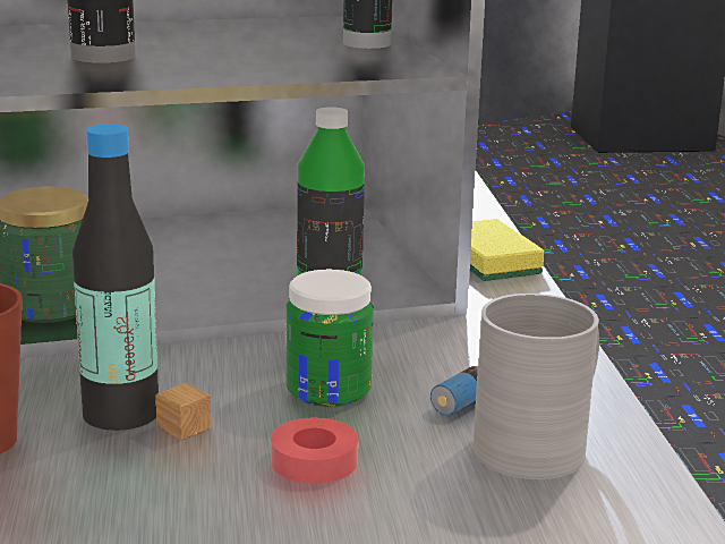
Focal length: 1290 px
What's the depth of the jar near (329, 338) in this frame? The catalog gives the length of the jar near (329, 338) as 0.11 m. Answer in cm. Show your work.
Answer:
True size ≈ 11.0 cm (as stated)
Endpoints: (327, 406), (331, 270)
Size in pixels = √((331 - 327)² + (406 - 270)²) = 136 px
Distance from the camera = focal length × true size / size in pixels = 1290 × 11.0 / 136 = 104.3 cm
